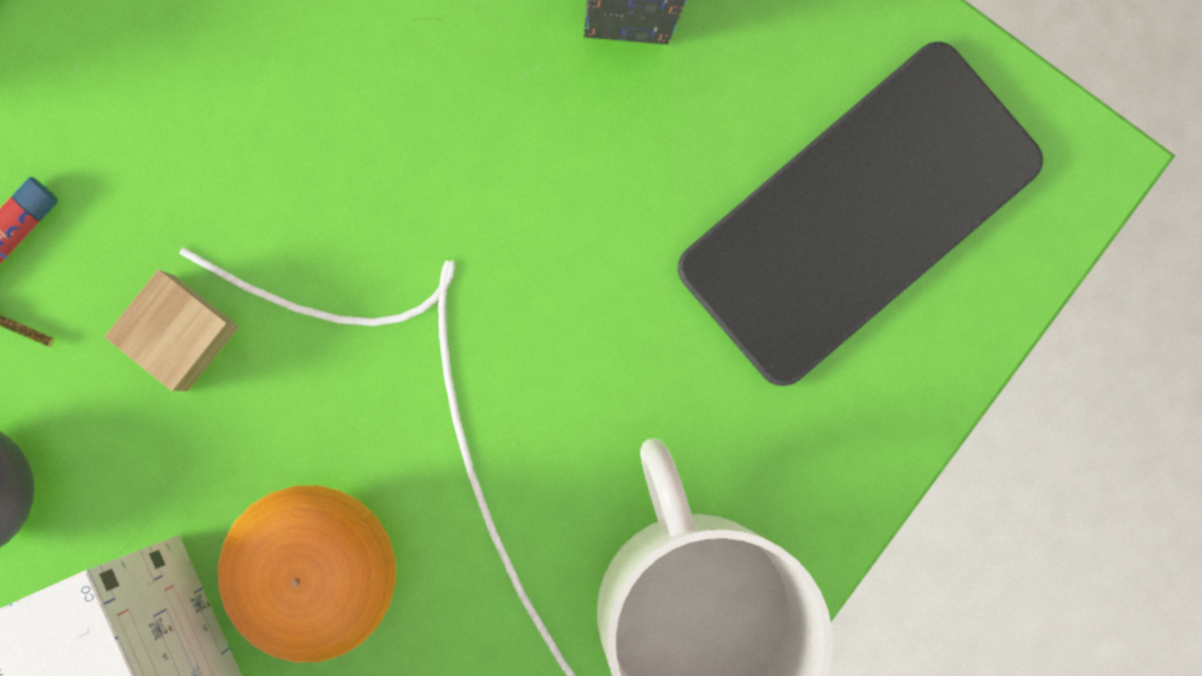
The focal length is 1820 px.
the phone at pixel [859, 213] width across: 2.9 inches
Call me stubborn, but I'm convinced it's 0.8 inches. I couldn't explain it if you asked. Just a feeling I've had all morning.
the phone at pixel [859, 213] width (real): 2.9 inches
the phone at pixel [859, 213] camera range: 30.4 inches
